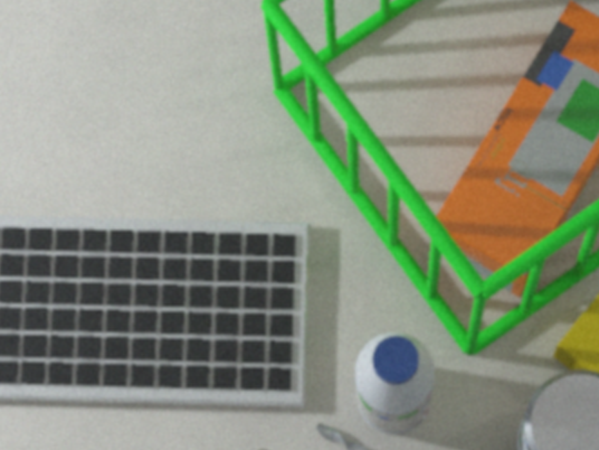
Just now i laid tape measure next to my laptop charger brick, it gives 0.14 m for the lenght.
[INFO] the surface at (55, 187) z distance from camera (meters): 1.84
